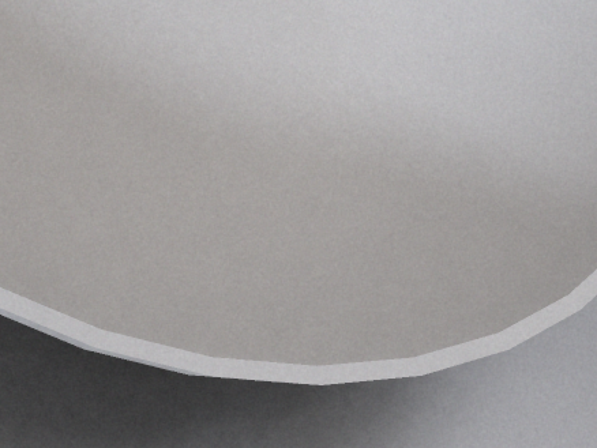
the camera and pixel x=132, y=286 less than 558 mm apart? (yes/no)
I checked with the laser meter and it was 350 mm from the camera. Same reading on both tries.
Yes.

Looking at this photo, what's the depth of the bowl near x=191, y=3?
404 mm.

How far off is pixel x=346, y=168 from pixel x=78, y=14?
68 mm.

